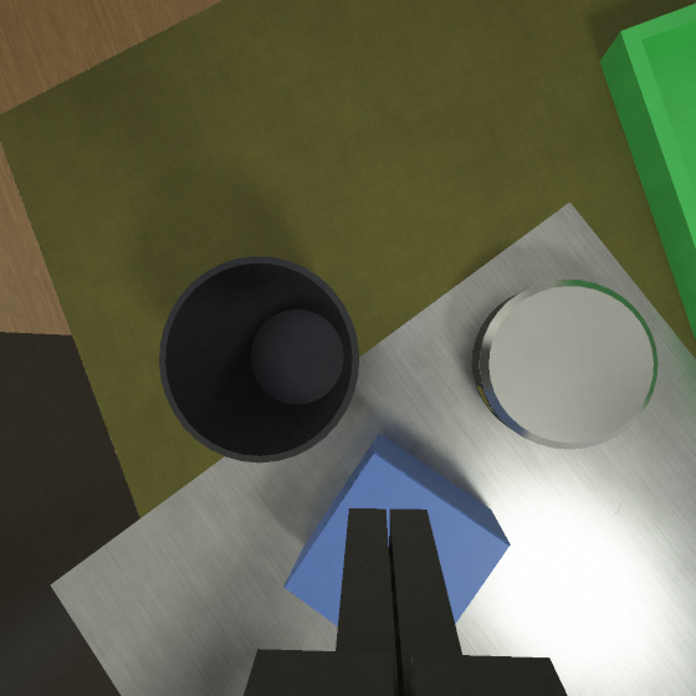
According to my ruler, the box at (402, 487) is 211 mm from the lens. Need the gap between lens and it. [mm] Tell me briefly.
The camera is 211 mm from the box at (402, 487).
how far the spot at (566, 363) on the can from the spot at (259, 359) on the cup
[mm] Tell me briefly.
I get 161 mm.
